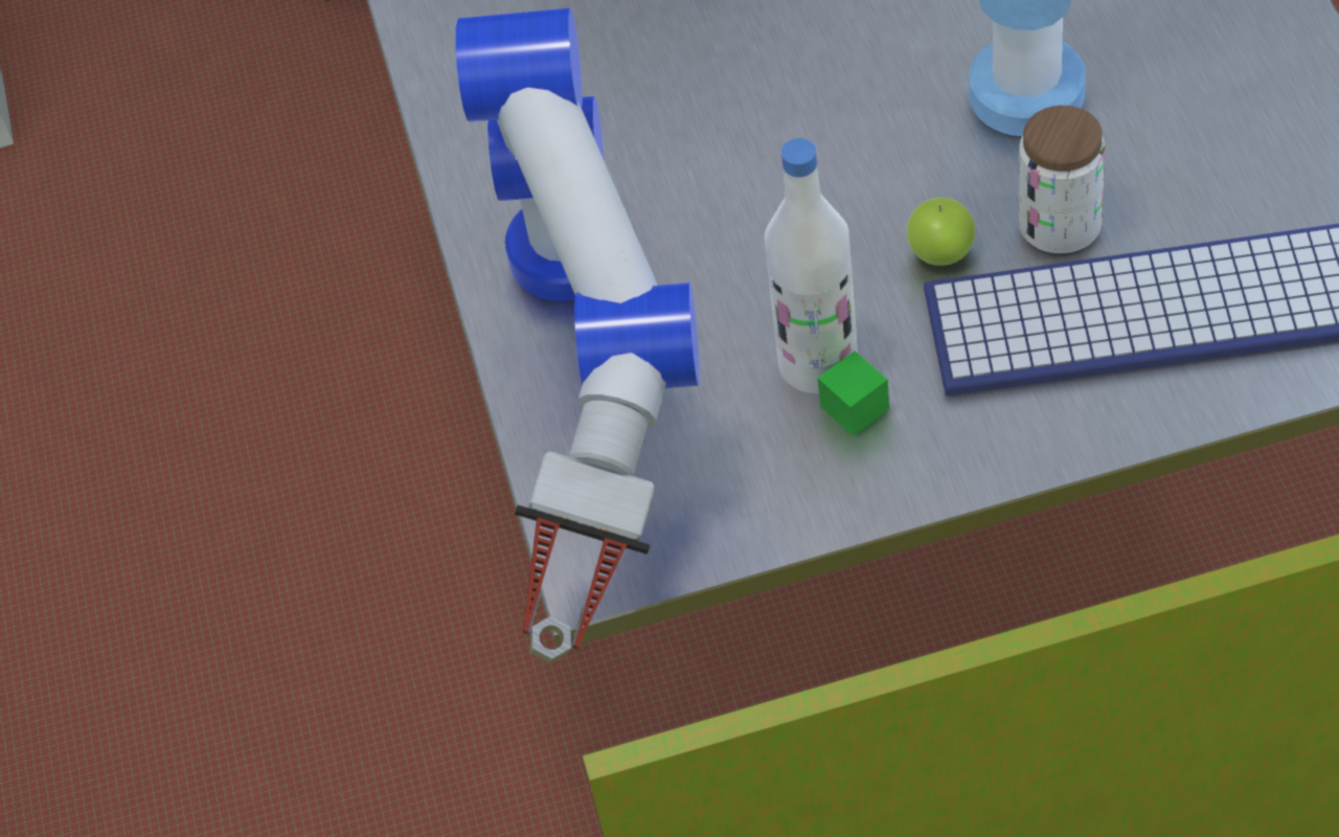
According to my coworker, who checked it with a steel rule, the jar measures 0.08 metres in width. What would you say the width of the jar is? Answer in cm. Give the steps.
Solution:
Actual span = 8.0 cm (given)
Answer: 8.0 cm
